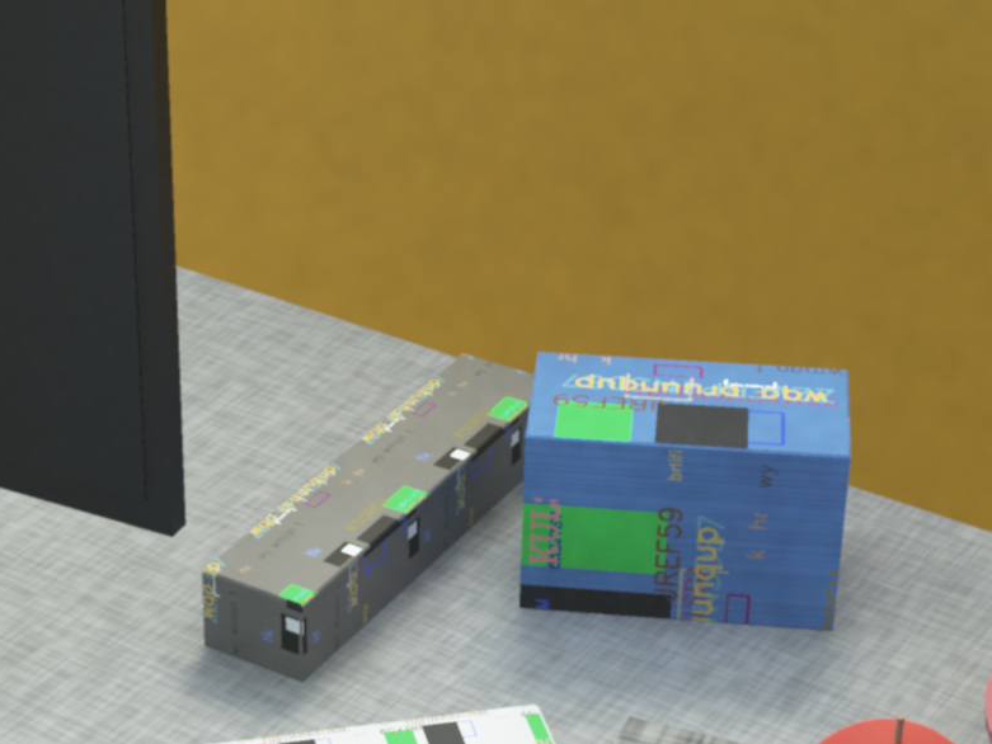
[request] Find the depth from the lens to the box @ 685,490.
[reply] around 105.4 centimetres
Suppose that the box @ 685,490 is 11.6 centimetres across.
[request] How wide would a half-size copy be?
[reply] 5.8 centimetres
